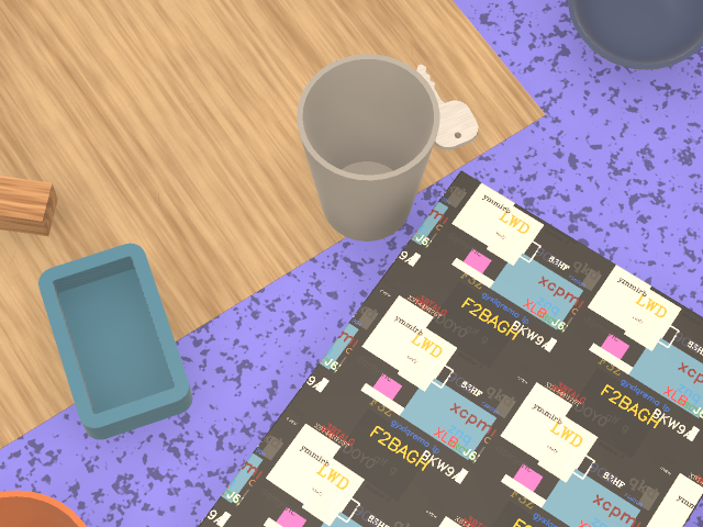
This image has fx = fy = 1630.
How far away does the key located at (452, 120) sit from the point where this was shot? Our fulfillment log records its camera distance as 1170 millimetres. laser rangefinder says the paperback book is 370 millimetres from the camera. 1170 millimetres
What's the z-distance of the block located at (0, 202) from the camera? About 1121 millimetres
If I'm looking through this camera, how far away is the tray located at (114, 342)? About 1104 millimetres
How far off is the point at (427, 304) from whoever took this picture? About 1045 millimetres
